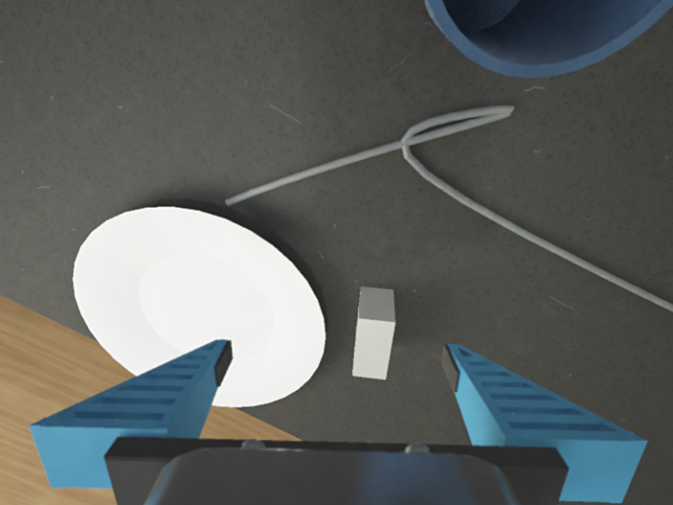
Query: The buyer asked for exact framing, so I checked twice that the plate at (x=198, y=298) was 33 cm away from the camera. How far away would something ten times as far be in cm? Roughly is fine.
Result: That comes to 330 cm.
